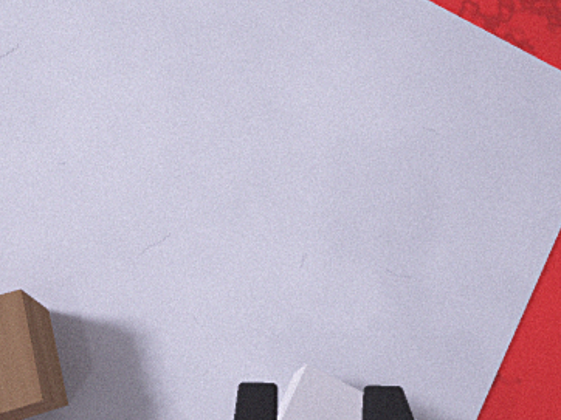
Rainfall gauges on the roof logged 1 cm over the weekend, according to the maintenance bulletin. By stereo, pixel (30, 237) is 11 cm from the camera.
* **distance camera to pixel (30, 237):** 11 cm.
